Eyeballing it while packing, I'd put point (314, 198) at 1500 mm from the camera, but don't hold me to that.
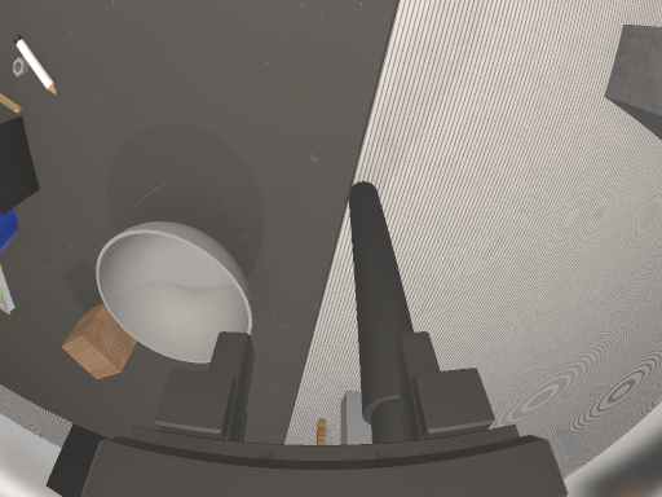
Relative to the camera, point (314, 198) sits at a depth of 257 mm.
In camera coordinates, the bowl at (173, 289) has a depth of 304 mm.
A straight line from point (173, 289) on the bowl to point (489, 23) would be 969 mm long.
